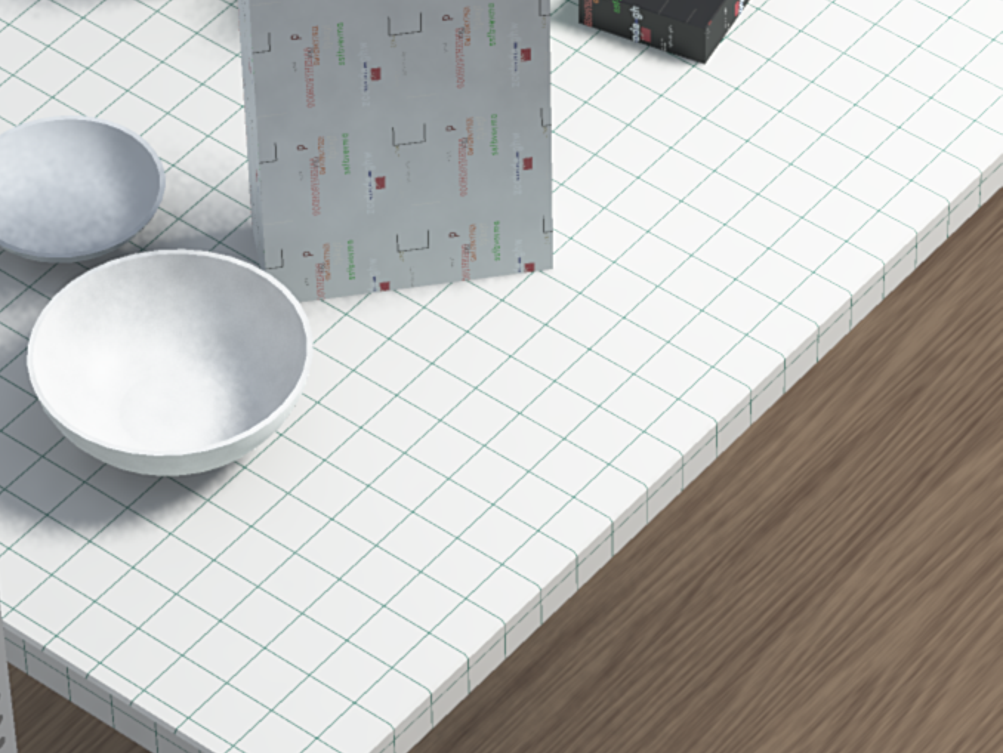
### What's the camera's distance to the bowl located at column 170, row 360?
3.1 meters

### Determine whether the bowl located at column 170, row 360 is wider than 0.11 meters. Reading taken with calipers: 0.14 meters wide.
Yes

